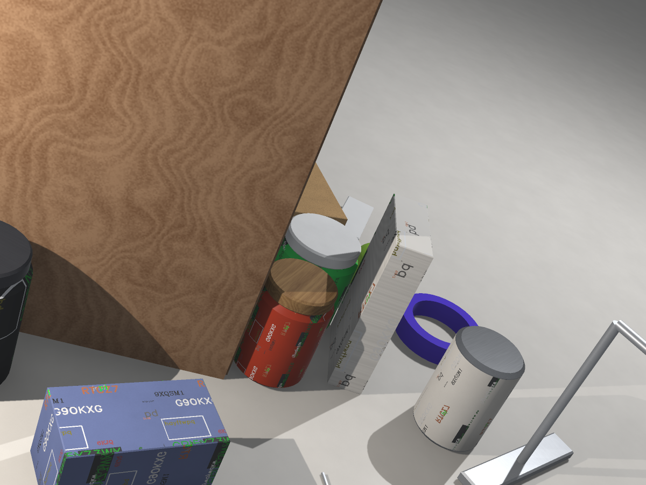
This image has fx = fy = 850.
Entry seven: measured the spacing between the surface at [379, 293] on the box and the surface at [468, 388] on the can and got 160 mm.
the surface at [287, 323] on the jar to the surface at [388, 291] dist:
131 mm
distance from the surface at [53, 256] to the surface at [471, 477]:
566 mm
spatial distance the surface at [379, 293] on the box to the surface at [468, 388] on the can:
160 mm
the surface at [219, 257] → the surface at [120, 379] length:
189 mm
